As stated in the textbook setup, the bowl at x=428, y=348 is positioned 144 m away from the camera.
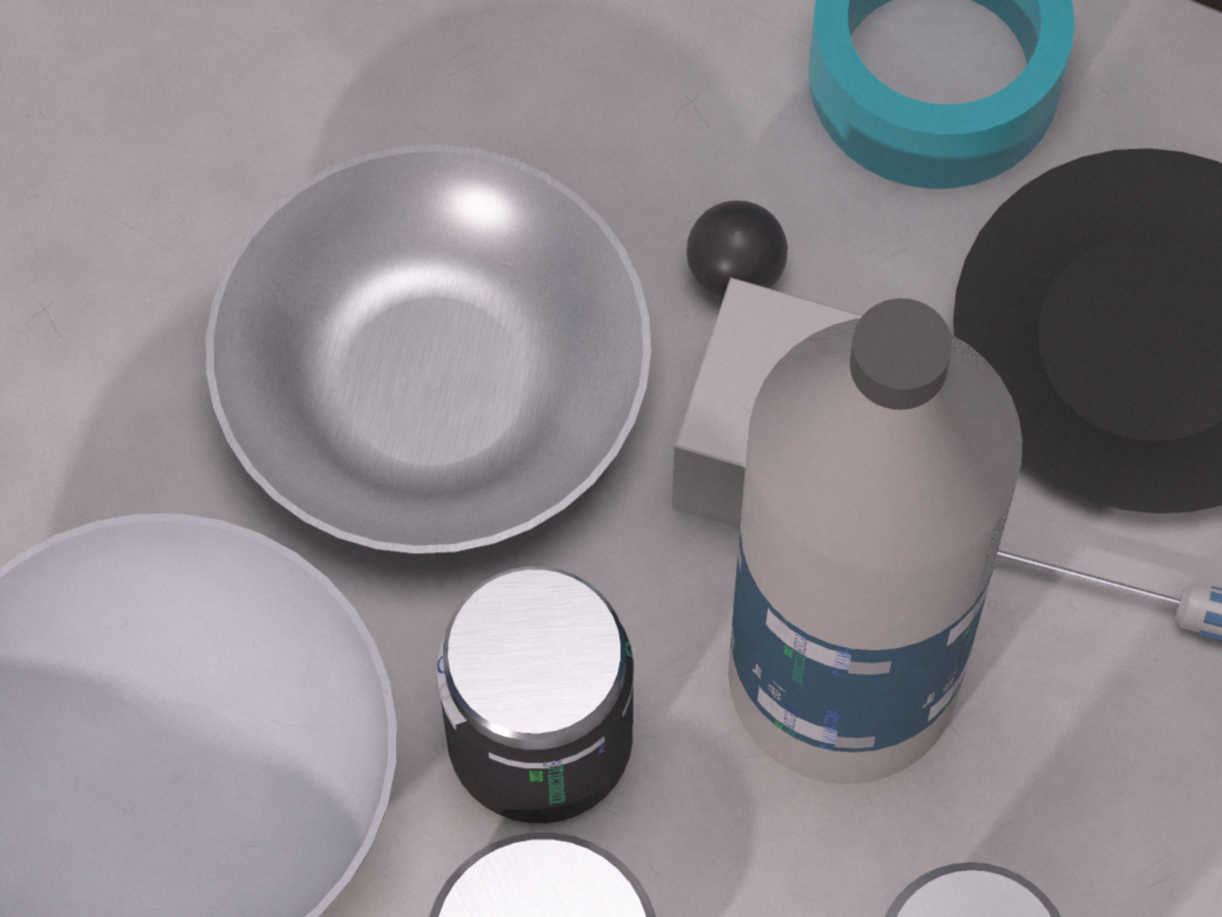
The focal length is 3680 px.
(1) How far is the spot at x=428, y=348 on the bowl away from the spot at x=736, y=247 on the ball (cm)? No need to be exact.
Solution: 13 cm.
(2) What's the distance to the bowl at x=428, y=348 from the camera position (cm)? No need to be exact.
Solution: It looks closer to 144 cm, so I'd double-check that 144 m.
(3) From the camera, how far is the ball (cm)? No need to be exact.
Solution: 142 cm.
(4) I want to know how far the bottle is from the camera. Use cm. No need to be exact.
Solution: 115 cm.
